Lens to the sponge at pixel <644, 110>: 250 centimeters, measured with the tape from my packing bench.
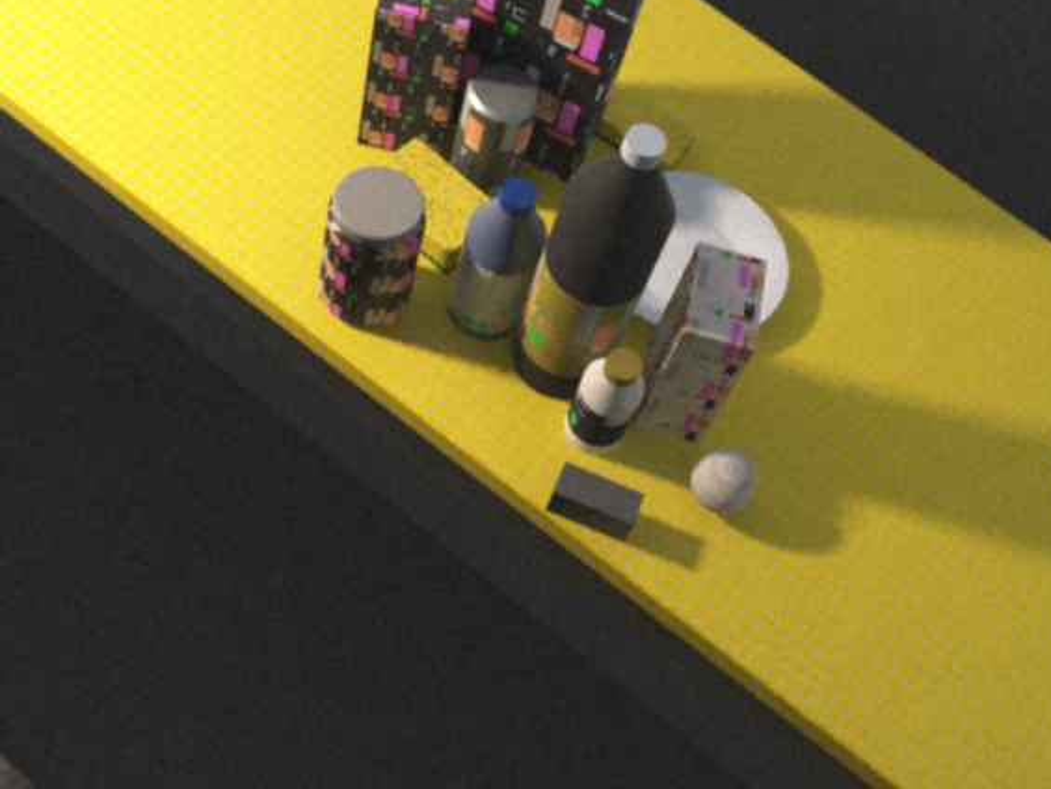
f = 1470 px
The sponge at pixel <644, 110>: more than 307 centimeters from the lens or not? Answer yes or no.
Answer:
No
